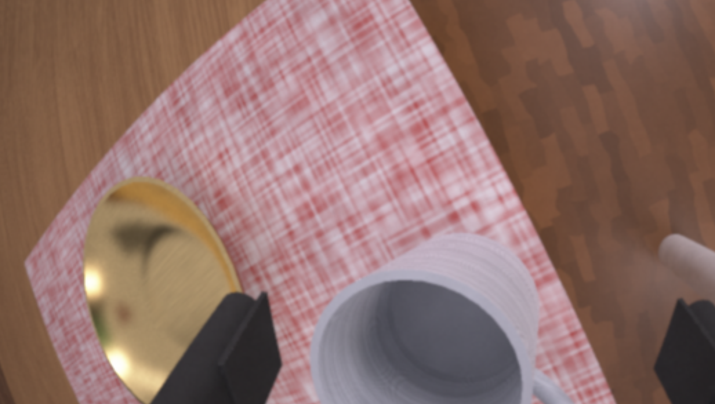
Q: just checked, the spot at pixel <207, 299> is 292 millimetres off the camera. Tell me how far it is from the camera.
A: 292 millimetres.
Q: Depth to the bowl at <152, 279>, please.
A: Around 315 millimetres.
